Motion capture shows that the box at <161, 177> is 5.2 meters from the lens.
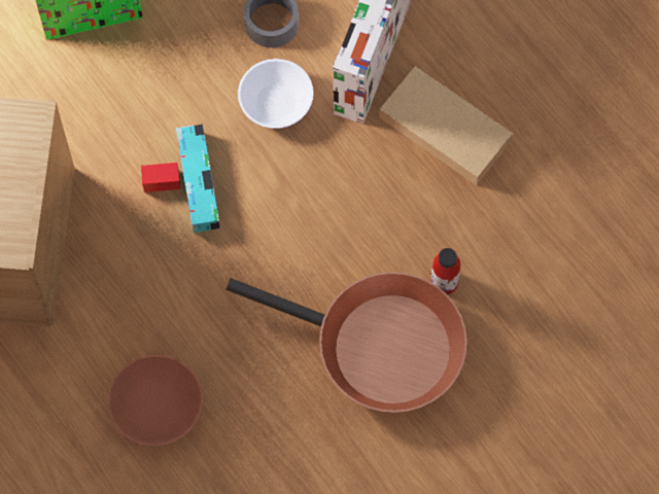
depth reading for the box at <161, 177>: 5.2 meters
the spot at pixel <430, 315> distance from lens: 5.1 meters
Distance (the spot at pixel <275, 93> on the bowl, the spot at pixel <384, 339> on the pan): 0.6 meters
